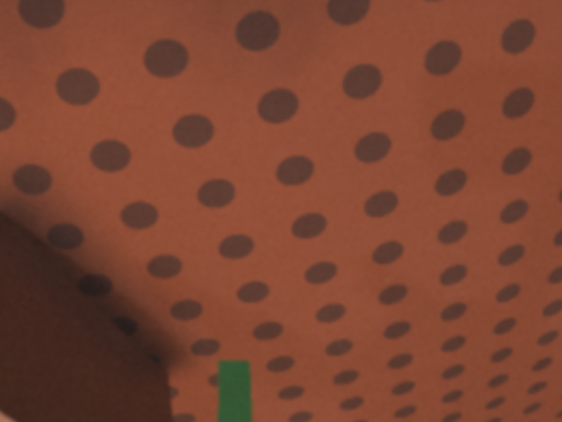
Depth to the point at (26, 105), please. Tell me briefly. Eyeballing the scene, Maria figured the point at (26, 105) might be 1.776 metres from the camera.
Roughly 0.158 metres.
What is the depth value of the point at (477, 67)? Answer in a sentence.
I'd say 0.178 metres.
